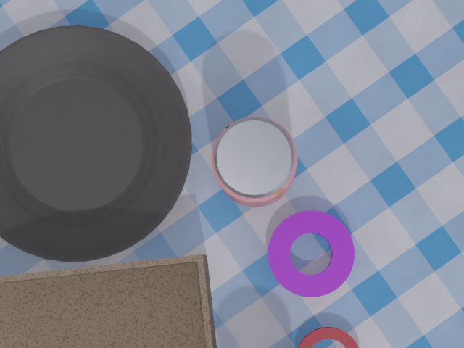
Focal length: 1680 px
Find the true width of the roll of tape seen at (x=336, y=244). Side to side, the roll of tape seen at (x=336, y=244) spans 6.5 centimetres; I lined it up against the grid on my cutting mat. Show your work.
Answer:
Real size = 6.5 cm (given)
No estimate is needed, so the answer is 6.5 cm.
